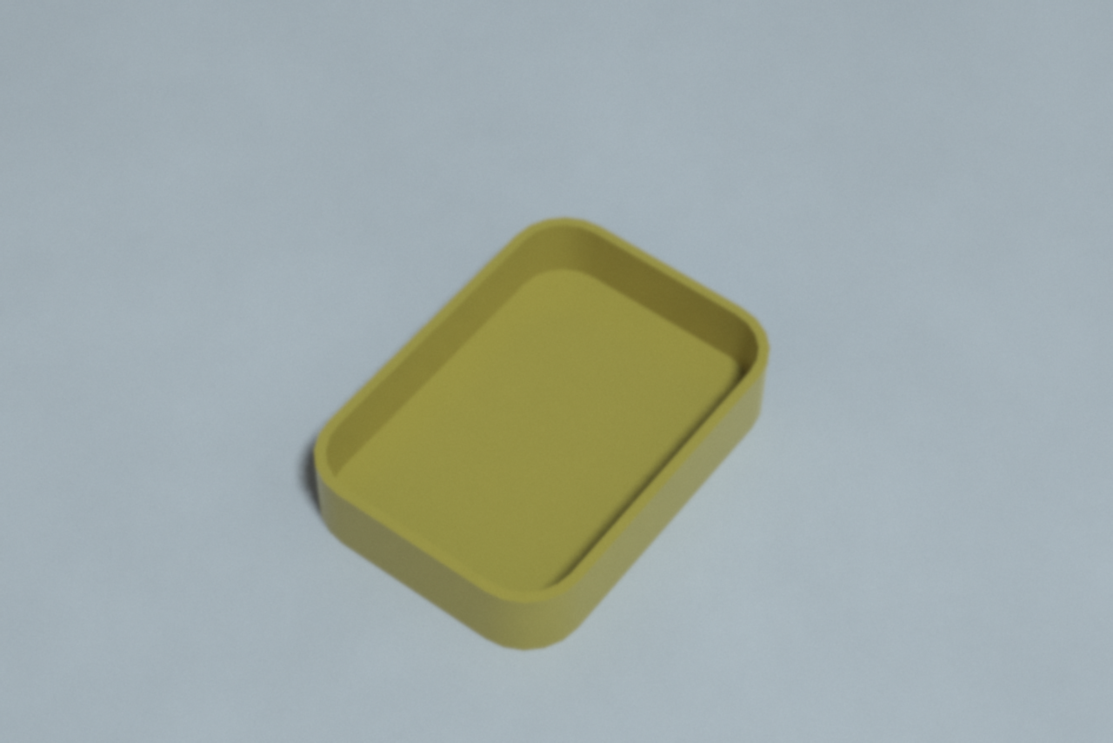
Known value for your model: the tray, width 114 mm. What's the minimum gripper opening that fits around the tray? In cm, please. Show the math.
True size ≈ 11.4 cm (your figure)
So the width is 11.4 cm.
